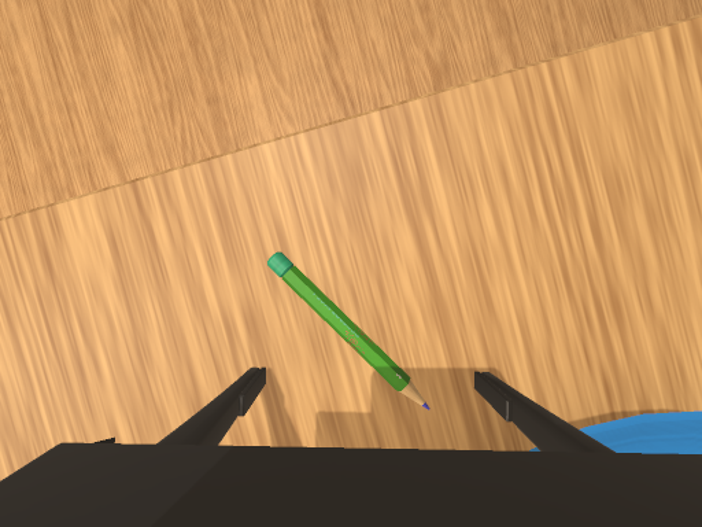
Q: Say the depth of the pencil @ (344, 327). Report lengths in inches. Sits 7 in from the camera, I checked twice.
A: 7 in
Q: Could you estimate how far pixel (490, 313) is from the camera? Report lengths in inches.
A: 7.3 in
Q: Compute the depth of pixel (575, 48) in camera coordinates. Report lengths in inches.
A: 39.3 in
